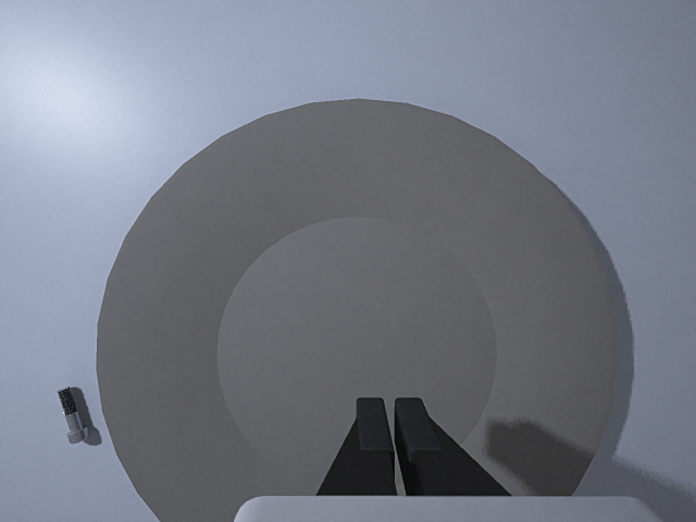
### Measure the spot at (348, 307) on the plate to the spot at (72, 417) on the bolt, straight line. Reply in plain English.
A straight line from the spot at (348, 307) on the plate to the spot at (72, 417) on the bolt would be 16 centimetres long.

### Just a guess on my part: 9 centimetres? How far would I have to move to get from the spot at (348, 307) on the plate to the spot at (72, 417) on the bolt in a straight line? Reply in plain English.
From the spot at (348, 307) on the plate to the spot at (72, 417) on the bolt it is 16 centimetres.

